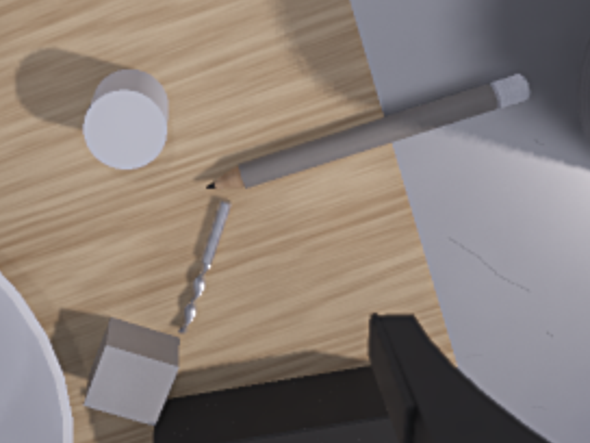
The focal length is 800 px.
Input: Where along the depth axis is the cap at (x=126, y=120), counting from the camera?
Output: 22.8 cm
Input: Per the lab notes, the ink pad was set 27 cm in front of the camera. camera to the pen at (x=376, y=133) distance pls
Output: 25.9 cm
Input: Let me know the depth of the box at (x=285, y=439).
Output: 27.8 cm
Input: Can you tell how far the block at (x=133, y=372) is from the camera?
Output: 27.3 cm
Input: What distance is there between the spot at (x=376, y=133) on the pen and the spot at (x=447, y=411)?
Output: 15.2 cm
